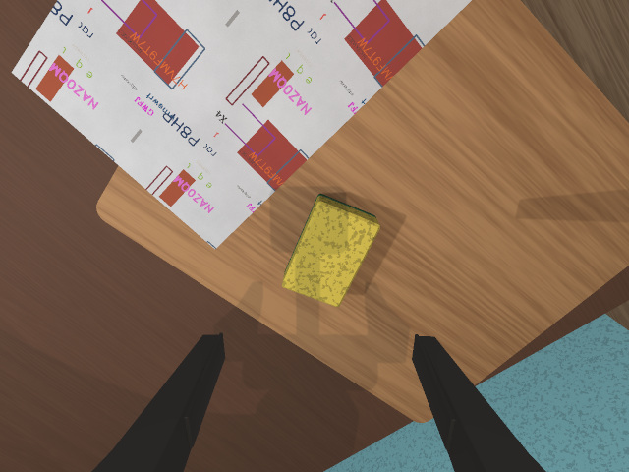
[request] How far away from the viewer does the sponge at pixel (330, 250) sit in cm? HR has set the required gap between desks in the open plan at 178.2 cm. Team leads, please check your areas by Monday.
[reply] approximately 29.4 cm
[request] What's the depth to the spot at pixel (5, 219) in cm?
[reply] approximately 31.7 cm
